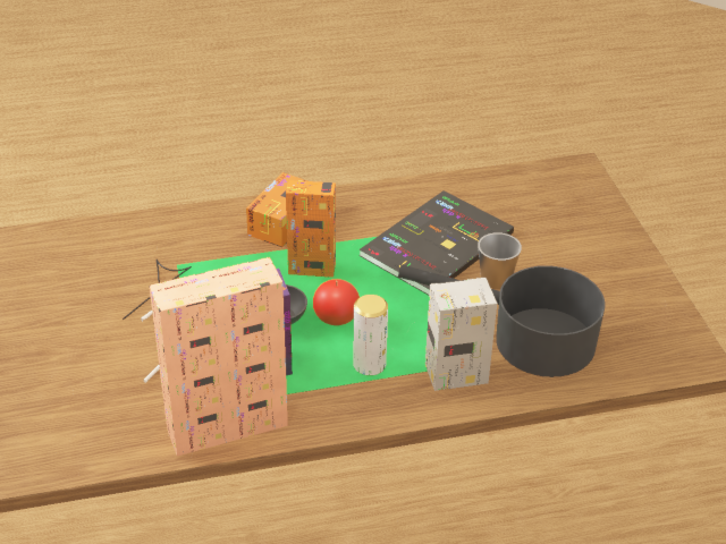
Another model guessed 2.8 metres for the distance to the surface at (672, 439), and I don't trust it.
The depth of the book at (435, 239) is 2.26 metres.
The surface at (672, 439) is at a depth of 2.93 metres.
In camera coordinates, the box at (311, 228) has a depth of 2.13 metres.
